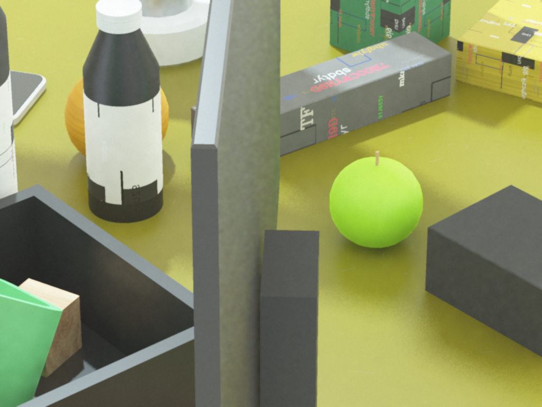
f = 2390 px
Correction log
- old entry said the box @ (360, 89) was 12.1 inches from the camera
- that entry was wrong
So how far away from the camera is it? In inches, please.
68 inches
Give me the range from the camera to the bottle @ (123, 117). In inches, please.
62.6 inches
